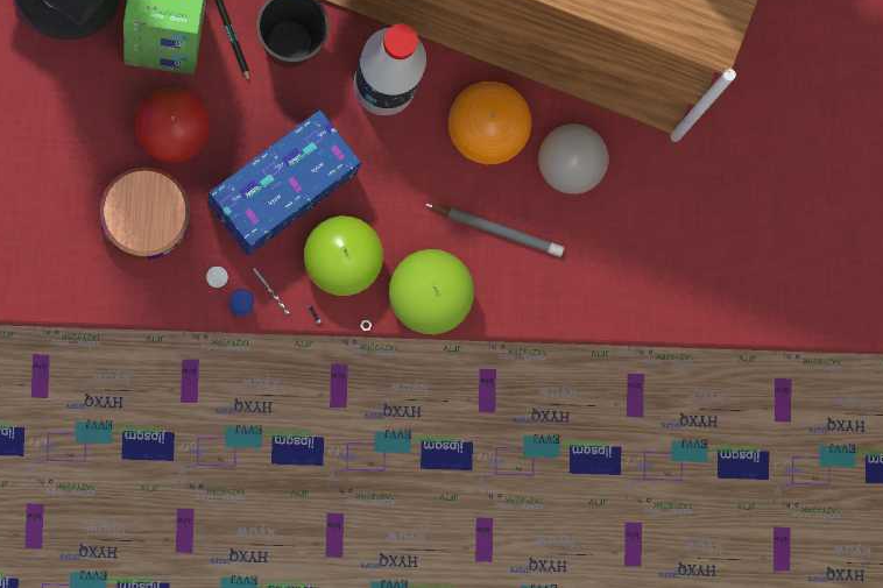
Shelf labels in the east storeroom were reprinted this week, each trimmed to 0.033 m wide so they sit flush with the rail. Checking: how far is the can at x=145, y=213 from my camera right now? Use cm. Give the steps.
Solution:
True size ≈ 8.4 cm
Edge pixels: (100, 213), (189, 213)
Size in the image = 189 − 100 = 89 px
Focal length ≈ 3740 px
Distance from the camera = focal length × true size / size in the image = 3740 × 8.4 / 89 = 353.0 cm
